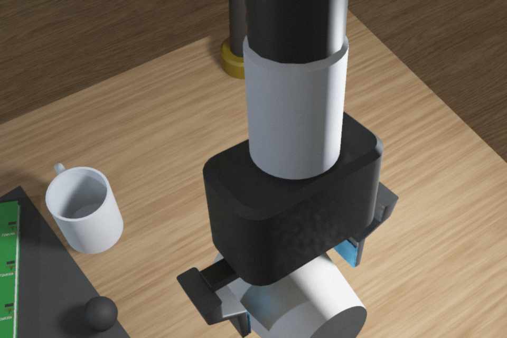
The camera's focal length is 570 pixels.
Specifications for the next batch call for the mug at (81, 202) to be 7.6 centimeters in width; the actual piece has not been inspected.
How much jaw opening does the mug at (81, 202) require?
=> Around 6.9 centimeters.
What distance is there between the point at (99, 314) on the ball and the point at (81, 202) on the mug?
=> Around 16.3 centimeters.
